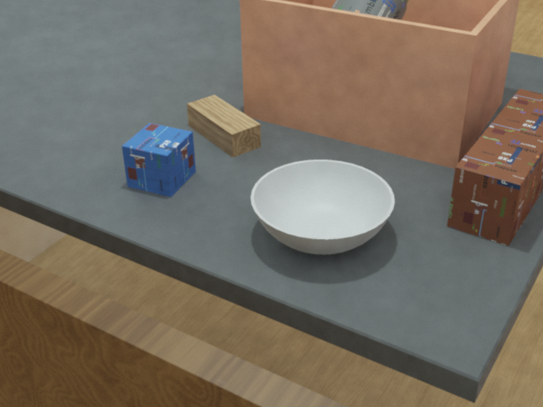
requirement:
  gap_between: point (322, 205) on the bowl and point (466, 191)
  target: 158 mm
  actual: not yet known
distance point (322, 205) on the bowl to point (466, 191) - 156 mm
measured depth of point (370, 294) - 726 mm
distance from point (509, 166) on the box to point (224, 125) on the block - 353 mm
